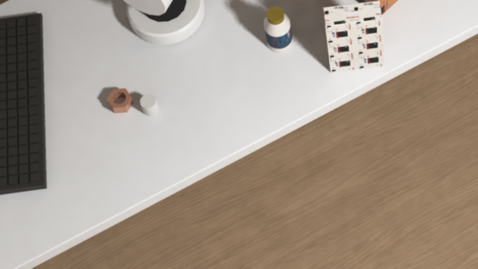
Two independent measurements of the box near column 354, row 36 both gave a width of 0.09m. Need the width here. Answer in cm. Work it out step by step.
Real span = 9.0 cm (as stated)
Answer: 9.0 cm
